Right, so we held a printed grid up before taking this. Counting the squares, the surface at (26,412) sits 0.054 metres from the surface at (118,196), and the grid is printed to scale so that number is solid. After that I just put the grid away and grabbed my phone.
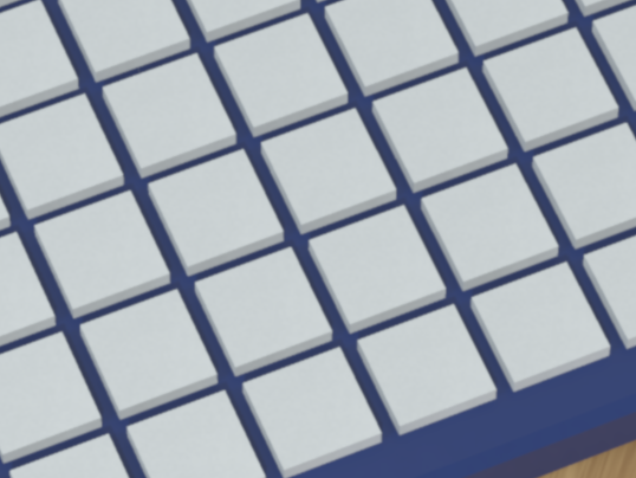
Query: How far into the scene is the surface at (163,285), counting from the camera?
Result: 1.022 metres.
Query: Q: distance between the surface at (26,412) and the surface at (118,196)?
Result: 0.054 metres.
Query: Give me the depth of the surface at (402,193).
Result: 1.033 metres.
